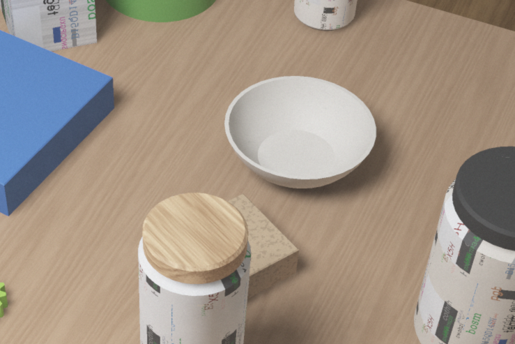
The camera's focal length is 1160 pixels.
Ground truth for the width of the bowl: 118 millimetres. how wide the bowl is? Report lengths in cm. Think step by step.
Real size ≈ 11.8 cm (from the question)
There's nothing to calculate: the width is 11.8 cm.
